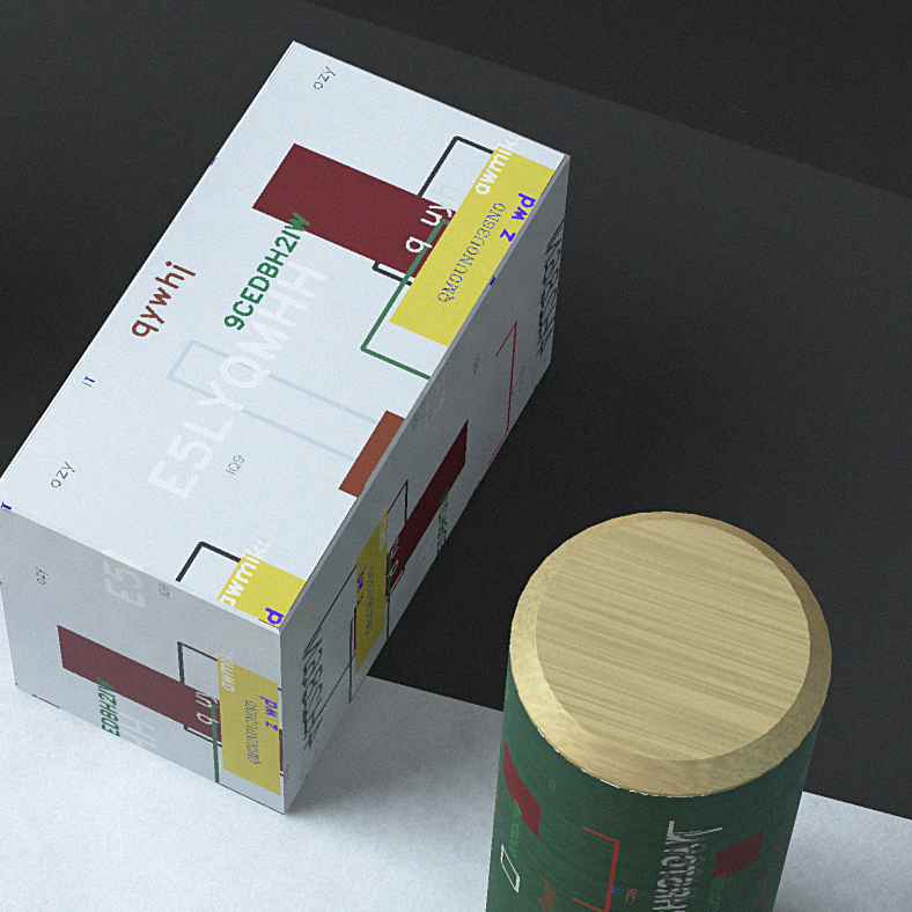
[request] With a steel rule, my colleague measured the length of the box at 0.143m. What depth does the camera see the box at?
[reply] 0.679m
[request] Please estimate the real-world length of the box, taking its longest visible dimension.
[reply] 0.143m
